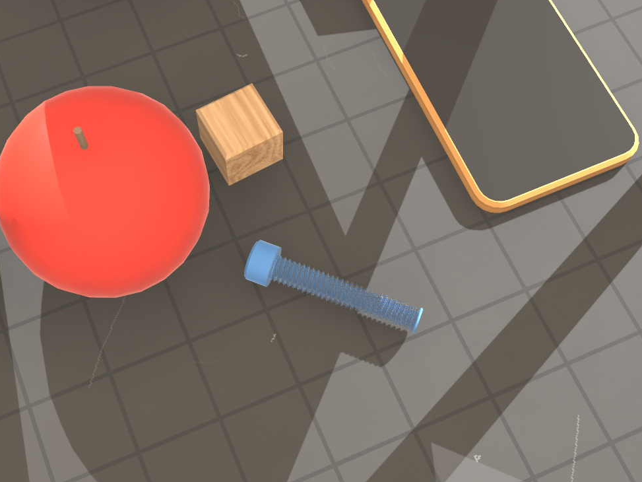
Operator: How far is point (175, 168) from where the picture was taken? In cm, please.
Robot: 29
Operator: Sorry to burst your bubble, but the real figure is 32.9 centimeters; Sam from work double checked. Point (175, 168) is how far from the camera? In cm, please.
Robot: 32.9
